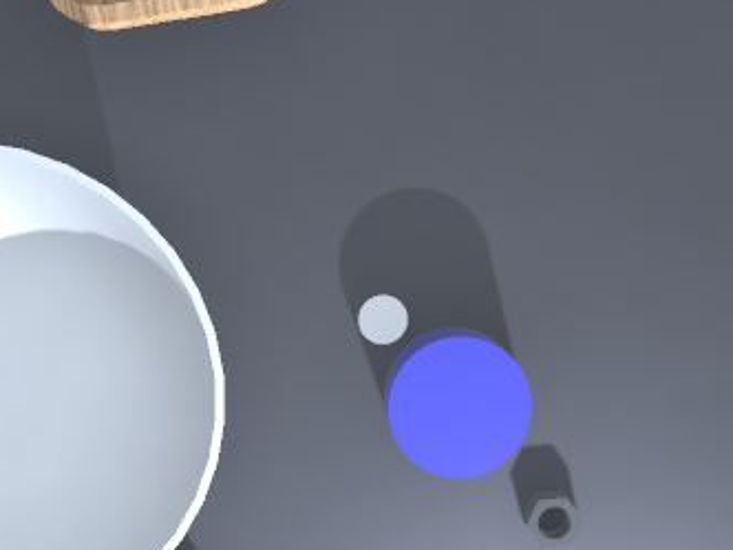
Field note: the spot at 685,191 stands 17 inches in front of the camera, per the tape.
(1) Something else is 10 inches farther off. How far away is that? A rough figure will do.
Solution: 27 inches.
